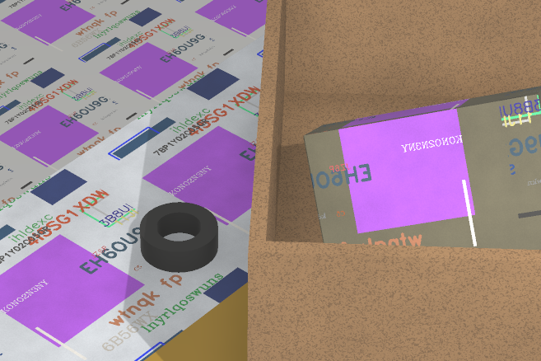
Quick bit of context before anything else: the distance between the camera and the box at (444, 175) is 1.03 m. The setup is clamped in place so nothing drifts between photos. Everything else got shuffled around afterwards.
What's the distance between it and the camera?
1.03 m
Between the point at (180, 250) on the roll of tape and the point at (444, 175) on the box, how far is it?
0.16 m
